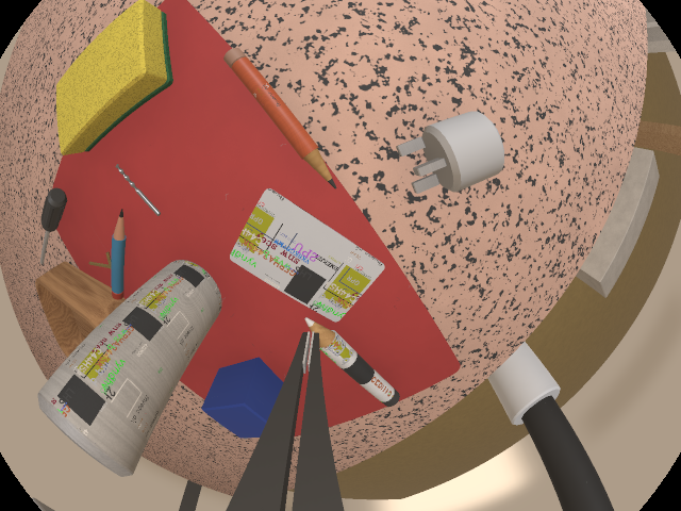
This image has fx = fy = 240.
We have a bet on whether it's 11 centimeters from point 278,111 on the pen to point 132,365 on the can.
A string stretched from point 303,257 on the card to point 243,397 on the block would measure 10.9 centimeters.
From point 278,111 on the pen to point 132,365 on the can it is 13.6 centimeters.
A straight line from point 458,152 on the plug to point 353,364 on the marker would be 14.9 centimeters long.
